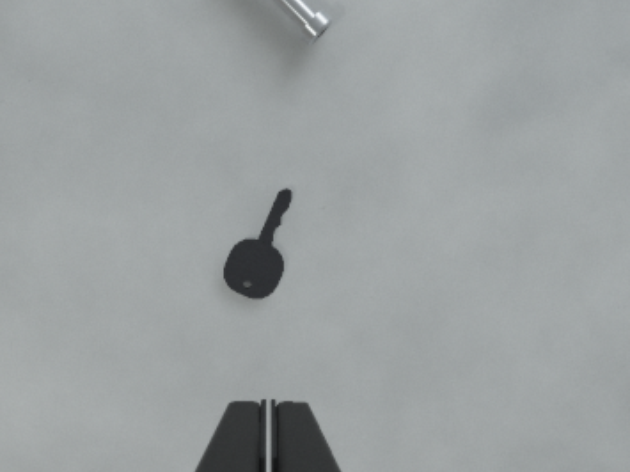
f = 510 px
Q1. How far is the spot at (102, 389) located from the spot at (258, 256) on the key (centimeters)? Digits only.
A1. 10.5

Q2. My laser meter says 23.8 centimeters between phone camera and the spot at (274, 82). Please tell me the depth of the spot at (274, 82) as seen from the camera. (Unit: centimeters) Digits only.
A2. 23.8

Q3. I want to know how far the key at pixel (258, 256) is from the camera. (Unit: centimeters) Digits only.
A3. 24.7

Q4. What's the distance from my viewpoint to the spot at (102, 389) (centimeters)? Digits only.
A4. 25.3

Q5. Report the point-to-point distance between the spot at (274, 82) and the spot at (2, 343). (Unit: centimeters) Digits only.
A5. 18.5

